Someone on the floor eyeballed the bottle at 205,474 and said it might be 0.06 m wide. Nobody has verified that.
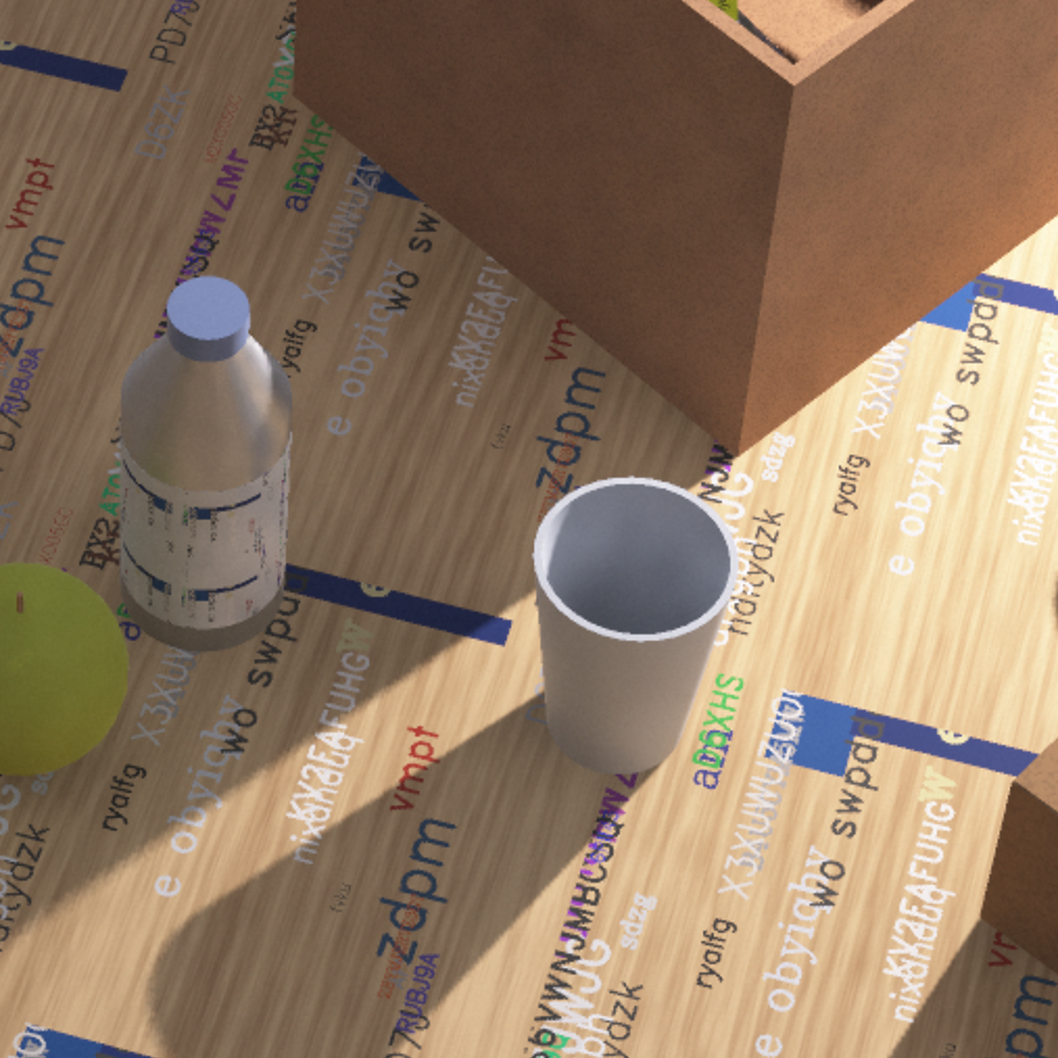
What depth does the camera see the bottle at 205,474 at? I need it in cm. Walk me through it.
Physical size ≈ 6.2 cm
Edges: (122, 463), (289, 463)
Size in pixels = 289 − 122 = 167 px
Focal length ≈ 5110 px
Distance = focal length × physical size ÷ size in pixels = 5110 × 6.2 ÷ 167 = 189.7 cm
